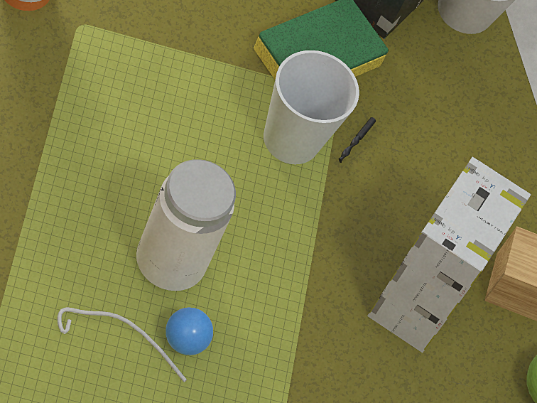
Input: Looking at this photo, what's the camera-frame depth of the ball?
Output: 1.75 metres
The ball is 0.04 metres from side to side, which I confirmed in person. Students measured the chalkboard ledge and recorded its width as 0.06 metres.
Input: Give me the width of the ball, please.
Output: 0.04 metres
